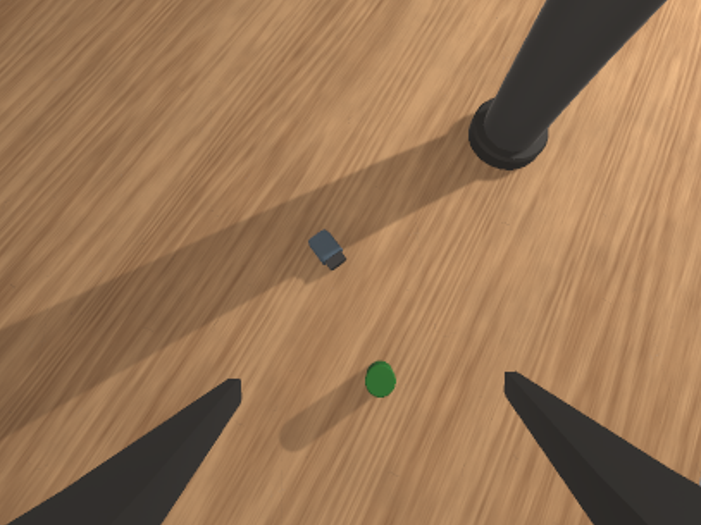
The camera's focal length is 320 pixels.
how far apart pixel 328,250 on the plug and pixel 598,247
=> 11.7 inches
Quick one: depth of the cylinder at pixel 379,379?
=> 10.8 inches
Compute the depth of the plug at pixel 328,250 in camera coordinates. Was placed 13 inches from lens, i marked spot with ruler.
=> 13 inches
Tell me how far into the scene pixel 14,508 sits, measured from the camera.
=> 12.6 inches
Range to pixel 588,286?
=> 12.3 inches
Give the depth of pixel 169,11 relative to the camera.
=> 17.2 inches
